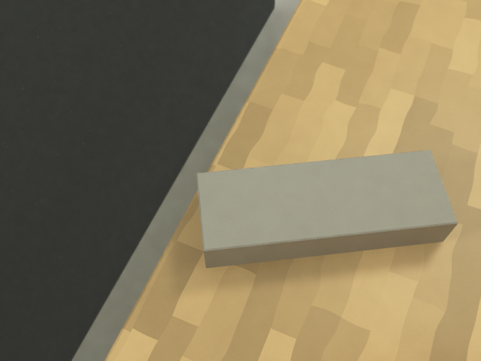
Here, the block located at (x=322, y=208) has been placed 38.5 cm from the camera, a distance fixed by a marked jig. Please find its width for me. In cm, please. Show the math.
Distance ~ 38.5 cm (given)
Edge pixels: (322, 161), (332, 253)
Size in pixels = sqrt((332 - 322)**2 + (253 - 161)**2) = 93 px
Focal length ~ 520 px
Actual size = distance * size in pixels / focal length = 38.5 * 93 / 520 = 6.9 cm
